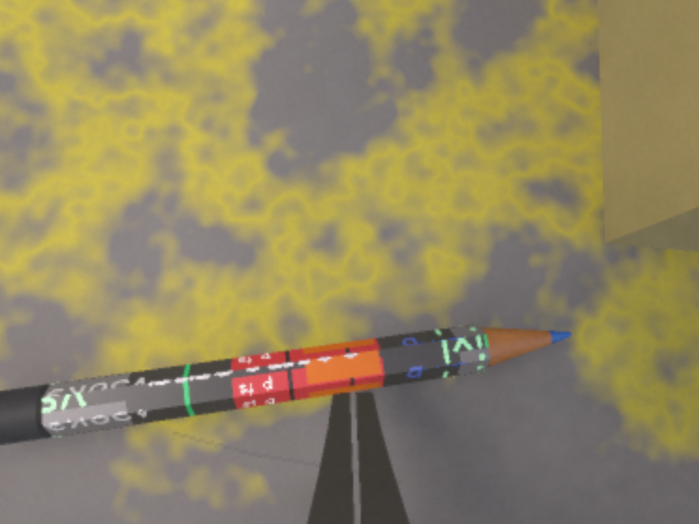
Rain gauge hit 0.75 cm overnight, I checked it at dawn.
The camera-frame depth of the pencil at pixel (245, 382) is 11.4 cm.
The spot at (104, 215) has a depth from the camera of 12.7 cm.
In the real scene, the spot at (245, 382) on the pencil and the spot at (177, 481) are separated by 2.8 cm, point to point.
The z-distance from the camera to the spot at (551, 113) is 14.4 cm.
